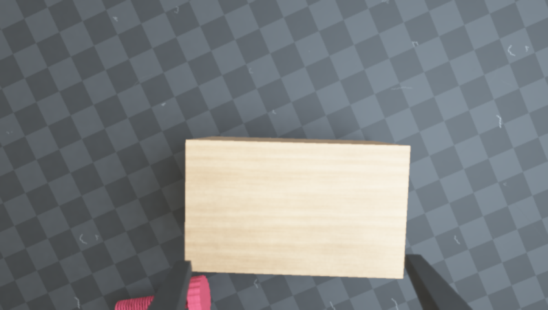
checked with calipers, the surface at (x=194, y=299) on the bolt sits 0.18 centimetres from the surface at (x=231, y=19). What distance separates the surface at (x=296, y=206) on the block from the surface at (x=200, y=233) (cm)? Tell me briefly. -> Around 4.3 centimetres.
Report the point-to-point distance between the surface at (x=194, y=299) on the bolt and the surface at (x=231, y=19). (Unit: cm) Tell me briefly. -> 0.18 centimetres can't be right. It looks like about 16 centimetres.
